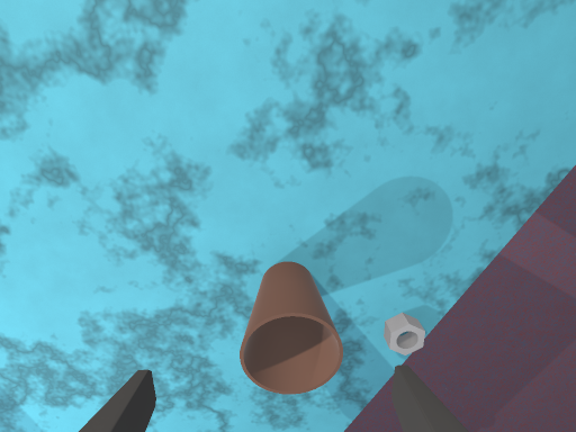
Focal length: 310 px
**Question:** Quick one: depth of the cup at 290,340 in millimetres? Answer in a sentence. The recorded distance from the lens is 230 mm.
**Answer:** The scene depth at the cup at 290,340 is 230 mm.

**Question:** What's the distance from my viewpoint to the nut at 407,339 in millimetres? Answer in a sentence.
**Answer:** The range from the camera to the nut at 407,339 is 275 mm.

